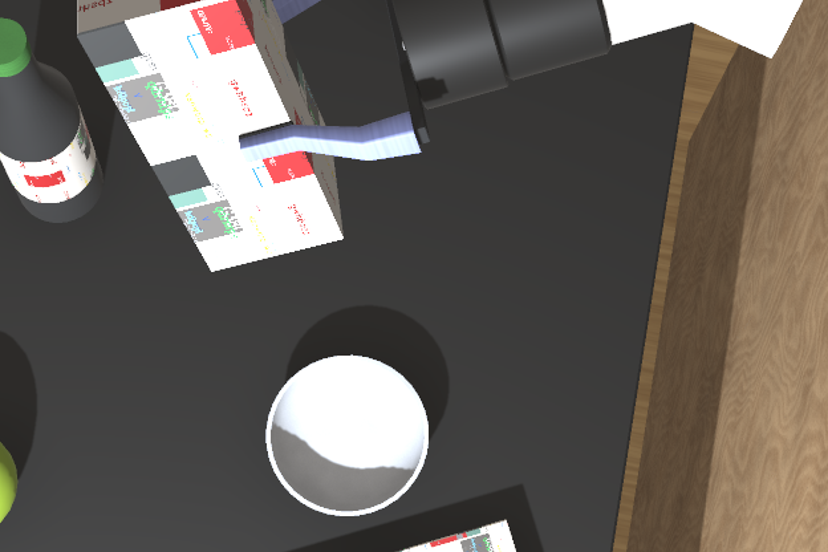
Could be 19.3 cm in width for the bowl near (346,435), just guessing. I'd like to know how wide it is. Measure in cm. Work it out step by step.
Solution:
Depth: about 111.5 cm
Endpoints: (267, 435), (427, 435)
Size in the image = 427 - 267 = 160 px
Focal length: about 1680 px
Physical size = depth * size in the image / focal length = 111.5 * 160 / 1680 = 10.6 cm
